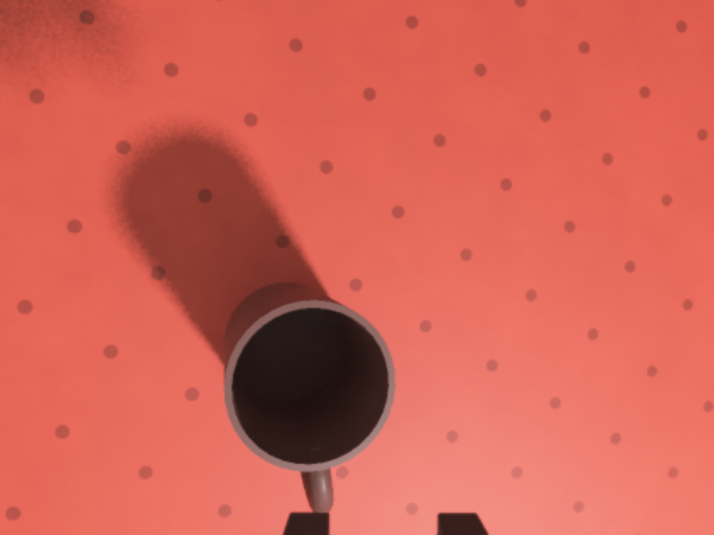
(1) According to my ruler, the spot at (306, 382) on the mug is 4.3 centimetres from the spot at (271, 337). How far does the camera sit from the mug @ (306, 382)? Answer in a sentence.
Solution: The distance between the lens and the mug @ (306, 382) is 48.8 centimetres.
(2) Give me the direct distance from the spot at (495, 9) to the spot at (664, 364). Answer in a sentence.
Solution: The Euclidean distance from the spot at (495, 9) to the spot at (664, 364) measures 32.7 centimetres.
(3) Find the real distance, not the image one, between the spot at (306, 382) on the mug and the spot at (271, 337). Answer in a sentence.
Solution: A straight line from the spot at (306, 382) on the mug to the spot at (271, 337) would be 4.3 centimetres long.
